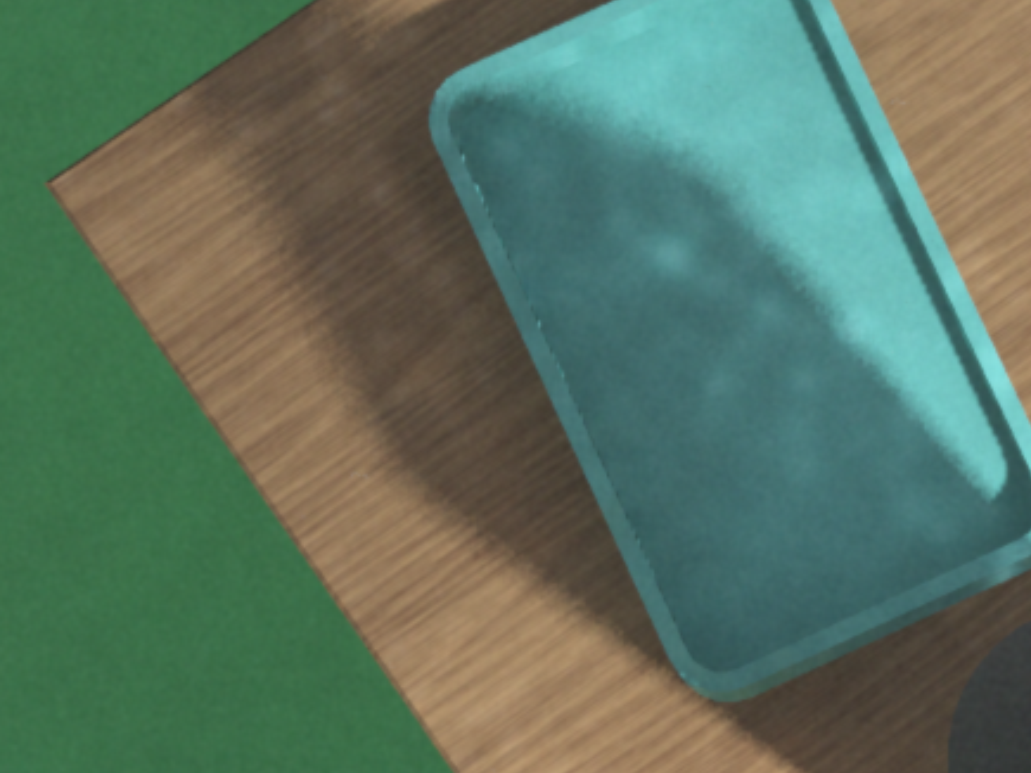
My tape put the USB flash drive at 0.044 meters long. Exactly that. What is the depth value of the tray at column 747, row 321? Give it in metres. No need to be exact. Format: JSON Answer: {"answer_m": 1.5}
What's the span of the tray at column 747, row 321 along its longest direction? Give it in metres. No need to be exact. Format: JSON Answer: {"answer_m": 0.2}
